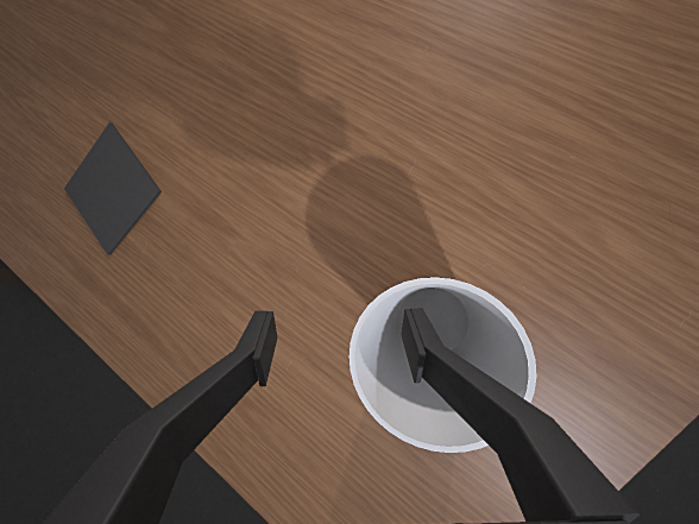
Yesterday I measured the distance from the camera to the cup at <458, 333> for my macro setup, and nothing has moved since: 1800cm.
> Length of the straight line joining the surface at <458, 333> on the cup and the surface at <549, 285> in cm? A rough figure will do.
7cm
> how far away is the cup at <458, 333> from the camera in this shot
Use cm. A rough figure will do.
1800cm can't be right. It looks like about 22cm.
